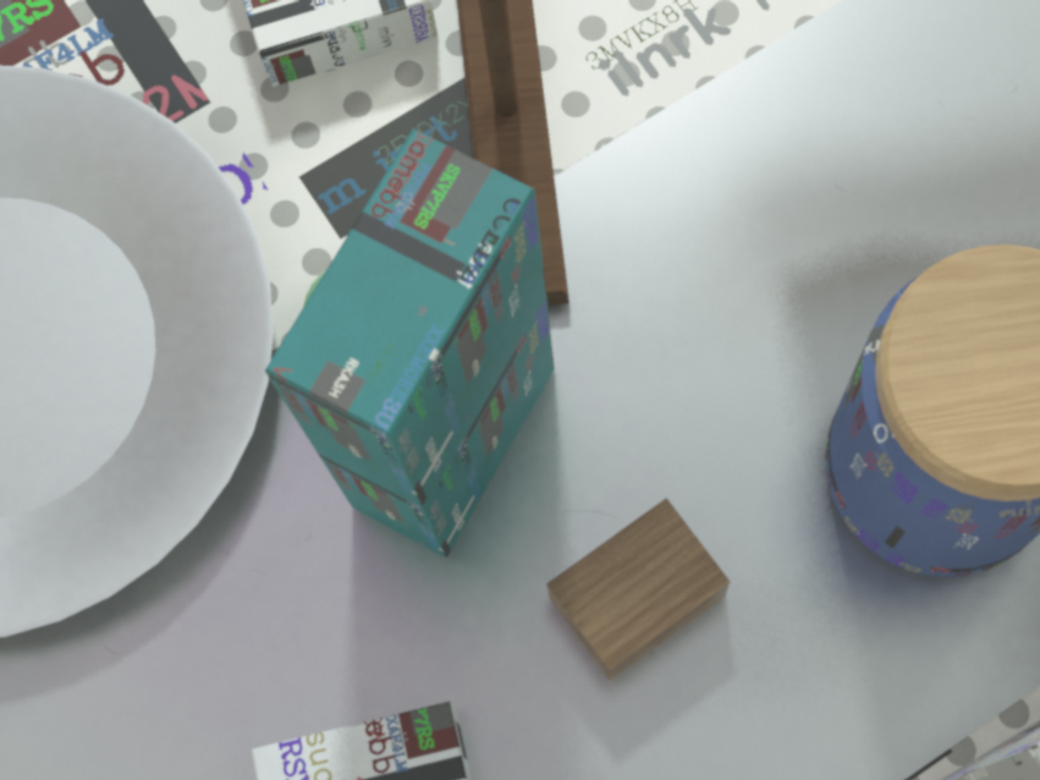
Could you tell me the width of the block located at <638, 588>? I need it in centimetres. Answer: about 5.4 centimeters
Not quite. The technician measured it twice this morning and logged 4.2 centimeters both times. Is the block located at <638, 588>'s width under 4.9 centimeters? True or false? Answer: true
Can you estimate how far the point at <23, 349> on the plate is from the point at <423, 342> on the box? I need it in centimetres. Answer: about 19.3 centimeters
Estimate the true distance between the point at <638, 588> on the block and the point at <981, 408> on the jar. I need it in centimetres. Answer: about 11.4 centimeters
